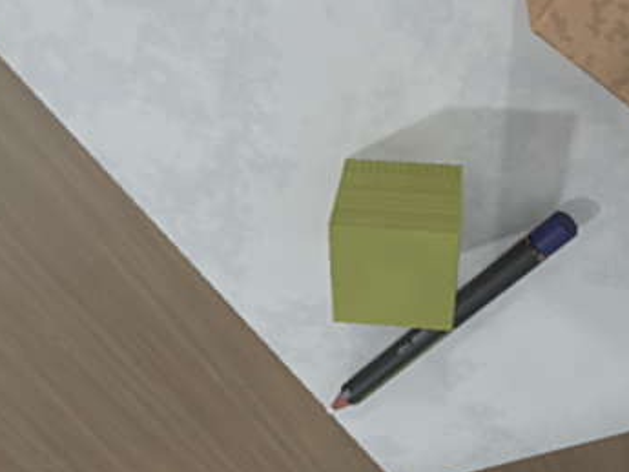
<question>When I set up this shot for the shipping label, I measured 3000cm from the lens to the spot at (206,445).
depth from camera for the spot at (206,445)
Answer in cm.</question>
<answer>3000cm can't be right. It looks like about 28.5cm.</answer>
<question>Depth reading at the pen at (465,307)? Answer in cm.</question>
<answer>20.8cm.</answer>
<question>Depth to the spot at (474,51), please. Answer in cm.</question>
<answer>17.1cm.</answer>
